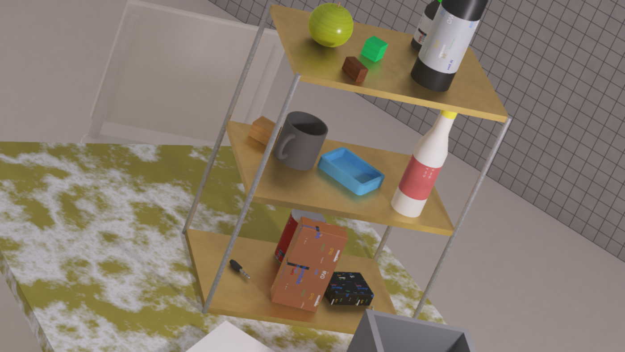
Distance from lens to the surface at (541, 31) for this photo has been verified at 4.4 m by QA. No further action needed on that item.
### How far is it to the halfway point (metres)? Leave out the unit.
2.2

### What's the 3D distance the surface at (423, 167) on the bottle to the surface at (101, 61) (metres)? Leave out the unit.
2.06

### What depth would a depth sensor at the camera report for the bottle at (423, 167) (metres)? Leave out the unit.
2.47

